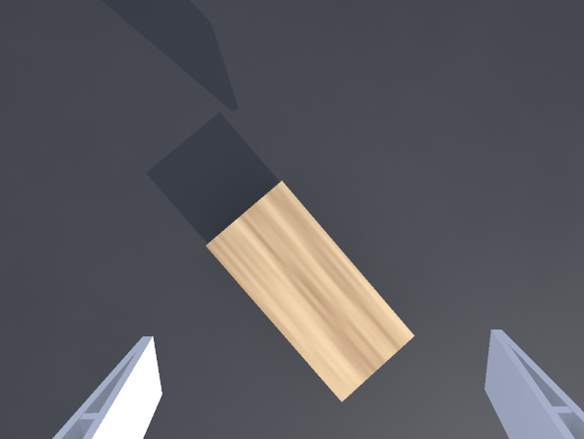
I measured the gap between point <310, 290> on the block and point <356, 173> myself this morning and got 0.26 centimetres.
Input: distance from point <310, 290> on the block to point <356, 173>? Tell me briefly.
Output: That 0.26 centimetres doesn't fit this picture. I'd estimate 5.1 centimetres.
